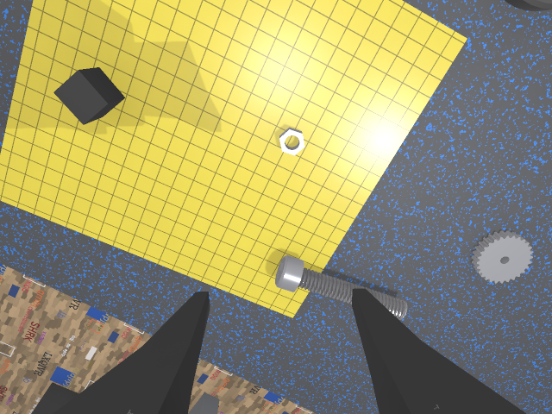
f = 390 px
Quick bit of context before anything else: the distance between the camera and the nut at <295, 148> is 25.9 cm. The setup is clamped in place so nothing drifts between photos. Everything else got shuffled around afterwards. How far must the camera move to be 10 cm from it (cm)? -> 15.9
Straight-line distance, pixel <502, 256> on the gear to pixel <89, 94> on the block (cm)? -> 30.6
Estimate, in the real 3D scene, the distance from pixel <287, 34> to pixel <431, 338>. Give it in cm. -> 27.1
